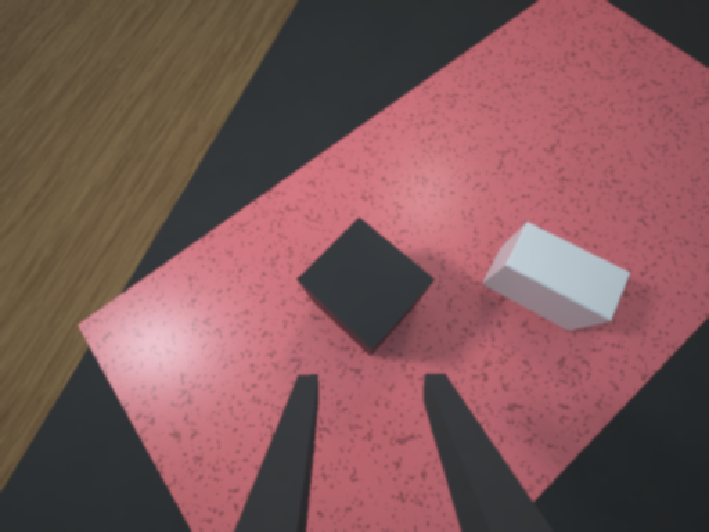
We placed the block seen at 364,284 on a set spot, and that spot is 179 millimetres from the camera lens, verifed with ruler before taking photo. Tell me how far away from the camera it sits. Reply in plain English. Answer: The block seen at 364,284 has a depth from the camera of 179 millimetres.
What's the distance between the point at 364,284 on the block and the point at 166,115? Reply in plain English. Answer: A straight line from the point at 364,284 on the block to the point at 166,115 would be 1113 millimetres long.
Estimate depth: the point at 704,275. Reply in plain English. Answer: Seen from the camera, the point at 704,275 lies at a depth of 235 millimetres.
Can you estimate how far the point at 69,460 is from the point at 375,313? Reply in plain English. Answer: The vector from the point at 375,313 to the point at 69,460 has a length of 213 millimetres.
